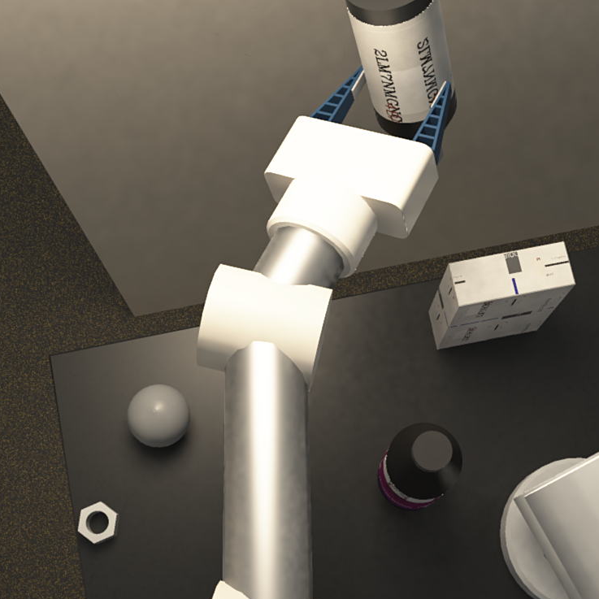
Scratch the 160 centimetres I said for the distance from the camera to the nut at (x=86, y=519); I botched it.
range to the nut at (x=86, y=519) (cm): 99.3
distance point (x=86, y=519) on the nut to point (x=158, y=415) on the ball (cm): 11.8
